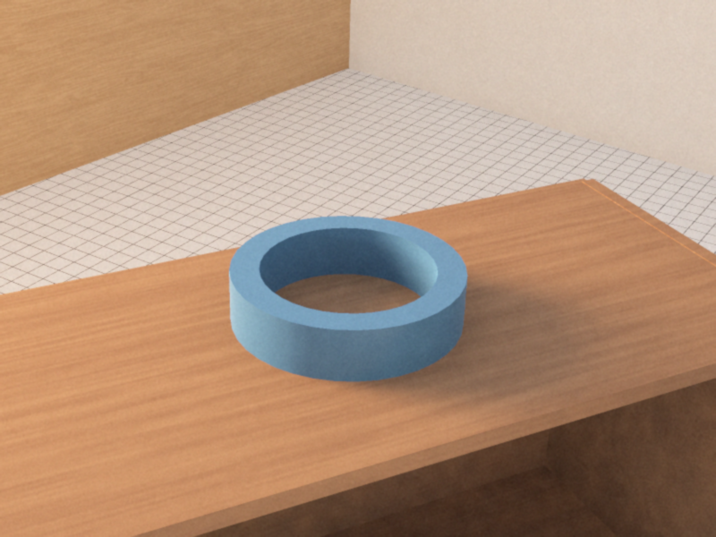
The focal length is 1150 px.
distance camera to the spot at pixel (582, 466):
69.1 cm
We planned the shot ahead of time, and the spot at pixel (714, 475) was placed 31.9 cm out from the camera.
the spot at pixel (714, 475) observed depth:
31.9 cm
